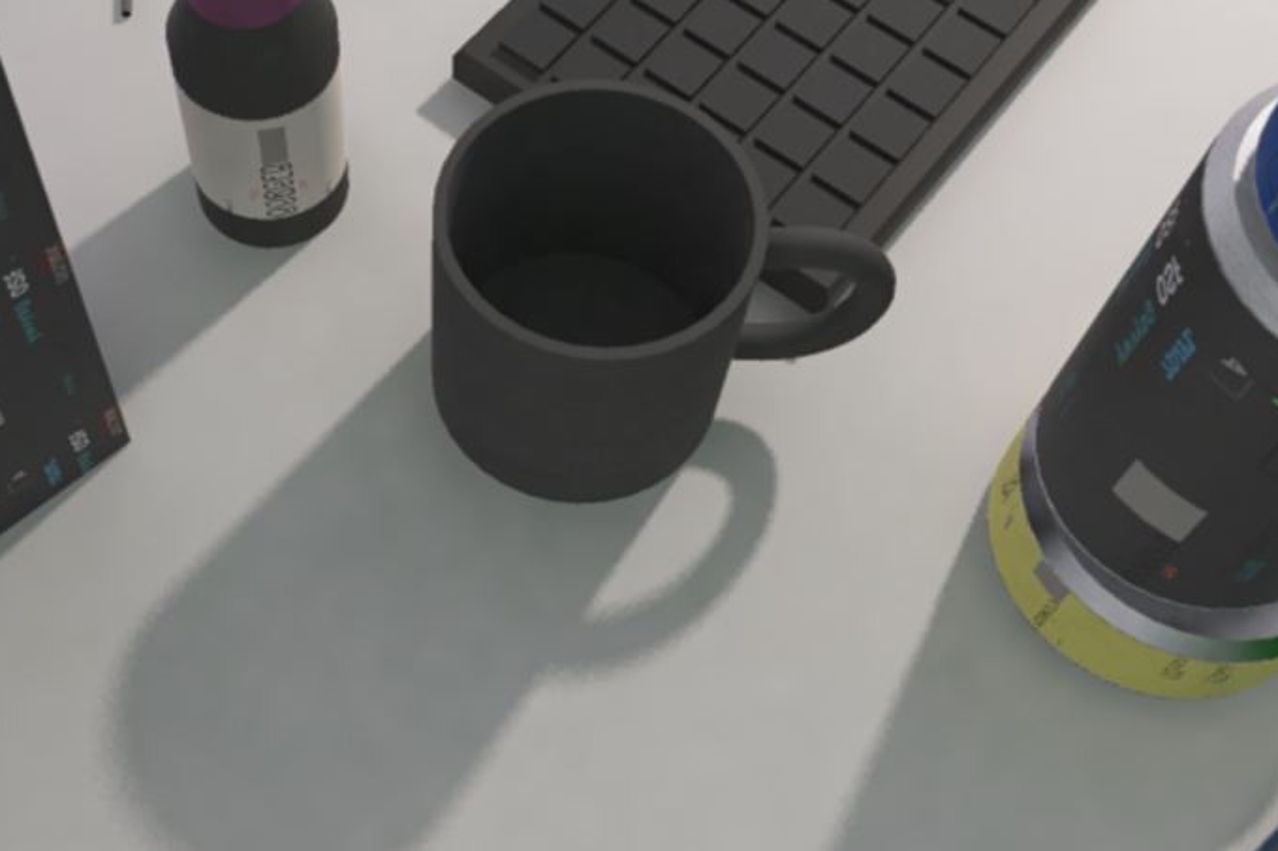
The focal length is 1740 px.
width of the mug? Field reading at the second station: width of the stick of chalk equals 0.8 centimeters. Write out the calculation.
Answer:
Depth ≈ 42.5 cm
Endpoints: (434, 398), (753, 165)
Size in the image = √((753 - 434)² + (398 - 165)²) = 395 px
Real size = depth × size in the image / focal length = 42.5 × 395 / 1740 = 9.6 cm
